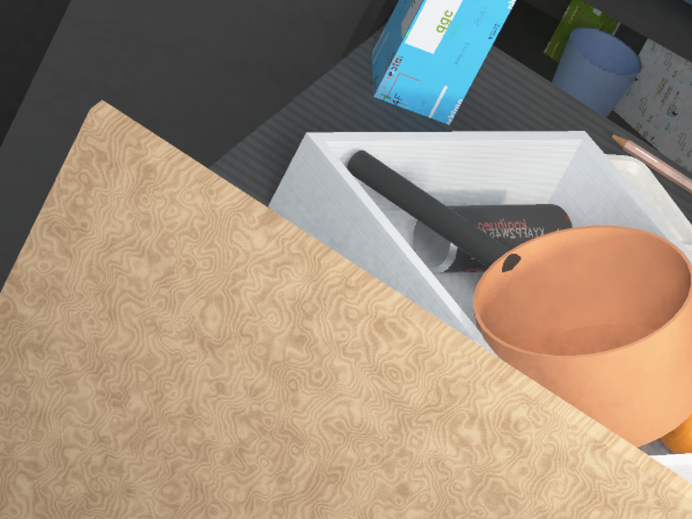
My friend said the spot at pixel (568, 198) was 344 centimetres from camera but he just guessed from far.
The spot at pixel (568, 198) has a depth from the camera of 431 centimetres.
